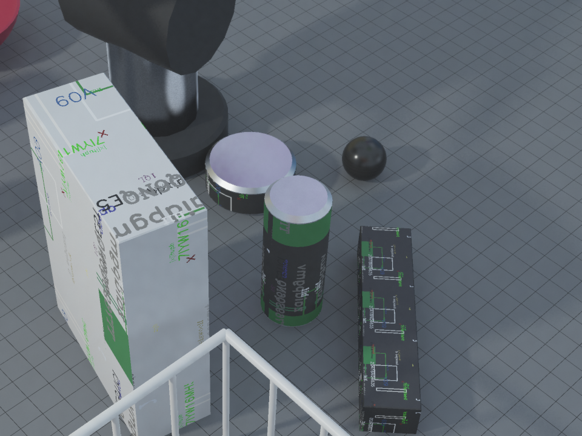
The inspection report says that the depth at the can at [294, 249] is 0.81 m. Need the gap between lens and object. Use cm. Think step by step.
Depth = 81.0 cm (from the question)
So the depth is 81.0 cm.
